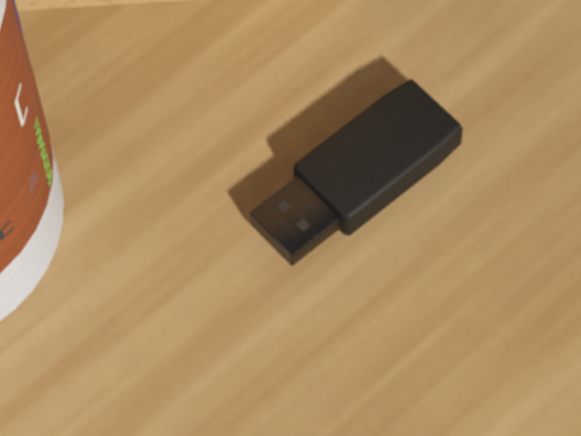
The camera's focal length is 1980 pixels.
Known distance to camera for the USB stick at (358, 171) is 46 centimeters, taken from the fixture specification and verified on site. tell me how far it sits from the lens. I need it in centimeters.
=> 46 centimeters
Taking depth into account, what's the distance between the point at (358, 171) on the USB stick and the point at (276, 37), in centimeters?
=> 5 centimeters
